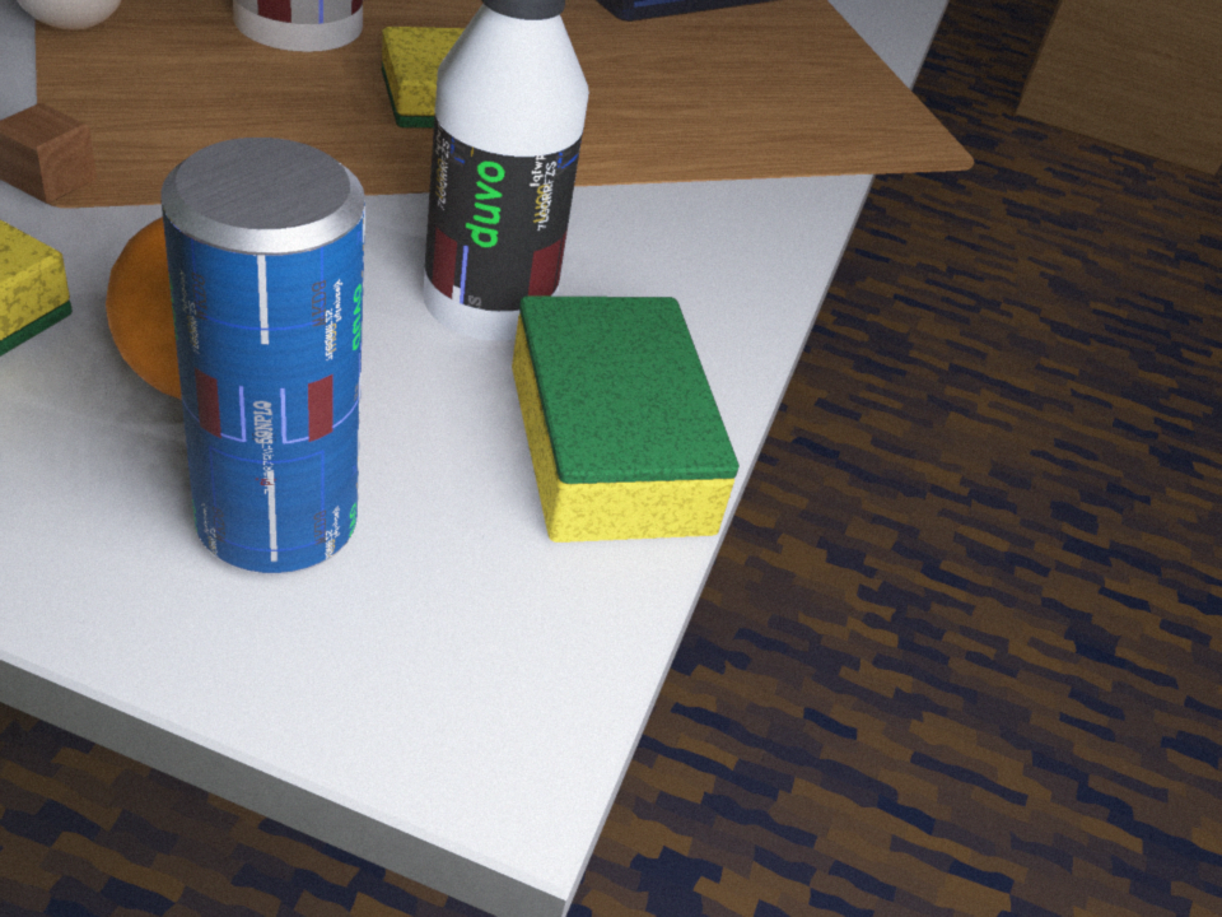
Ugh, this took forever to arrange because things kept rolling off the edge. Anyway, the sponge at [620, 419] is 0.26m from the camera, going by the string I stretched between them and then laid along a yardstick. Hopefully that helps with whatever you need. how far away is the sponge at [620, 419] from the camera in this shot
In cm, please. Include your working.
Depth: about 26.0 cm (given)
So the depth is 26.0 cm.
